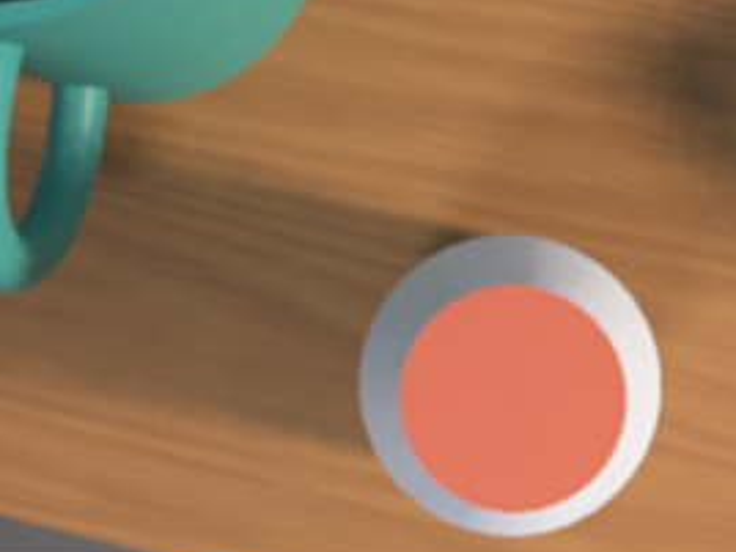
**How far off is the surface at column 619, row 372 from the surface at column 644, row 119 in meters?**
Approximately 0.107 m.

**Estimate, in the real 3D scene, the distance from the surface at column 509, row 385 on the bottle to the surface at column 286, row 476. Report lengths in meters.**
About 0.108 m apart.

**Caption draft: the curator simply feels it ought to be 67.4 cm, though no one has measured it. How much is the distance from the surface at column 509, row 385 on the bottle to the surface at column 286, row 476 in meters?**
I get 0.108 m.

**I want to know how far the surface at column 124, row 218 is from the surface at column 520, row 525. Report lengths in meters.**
About 0.114 m, straight-line.

